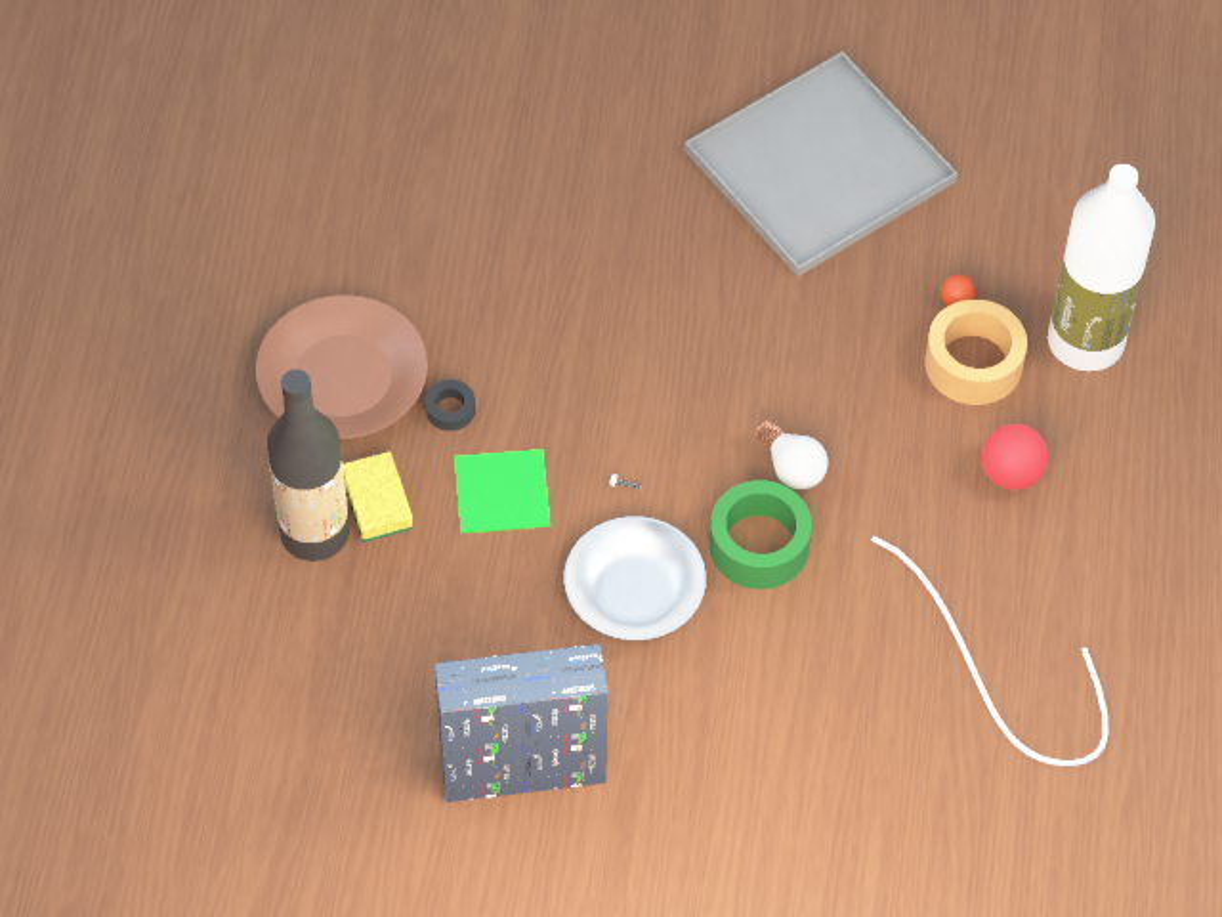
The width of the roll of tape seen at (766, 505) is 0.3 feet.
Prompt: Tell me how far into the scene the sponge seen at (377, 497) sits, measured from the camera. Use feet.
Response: 10.7 feet

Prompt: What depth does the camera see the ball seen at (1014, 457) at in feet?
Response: 10.7 feet

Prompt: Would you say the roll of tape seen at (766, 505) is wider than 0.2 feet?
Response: yes

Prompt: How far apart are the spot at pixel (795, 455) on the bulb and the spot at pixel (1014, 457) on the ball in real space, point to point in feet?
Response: 0.7 feet

